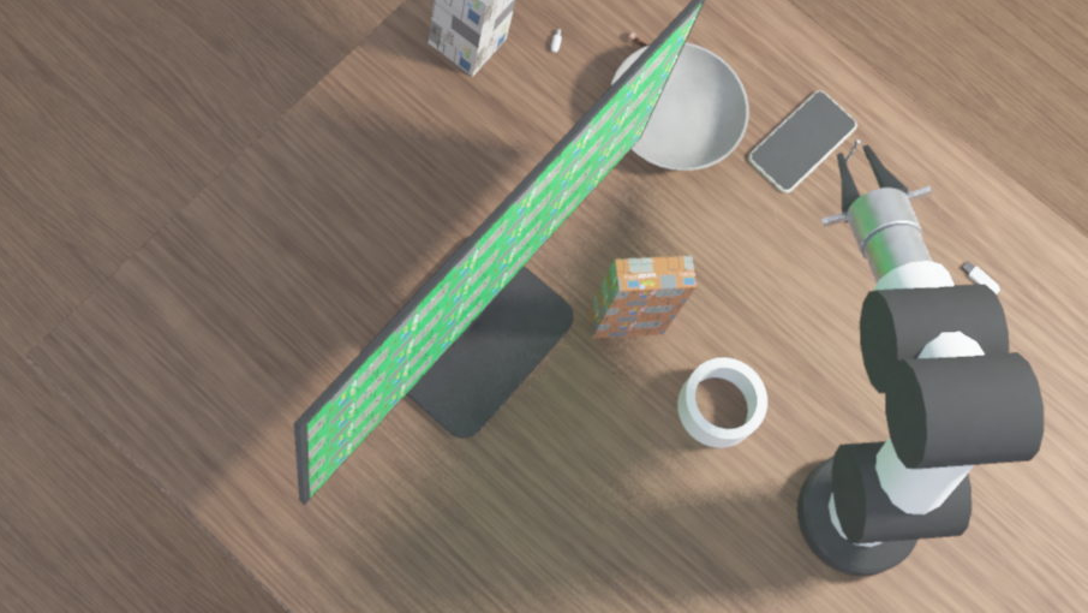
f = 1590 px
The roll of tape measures 0.11 meters across.
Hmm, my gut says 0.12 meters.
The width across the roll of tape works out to 0.11 meters.
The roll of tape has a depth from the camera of 1.94 meters.
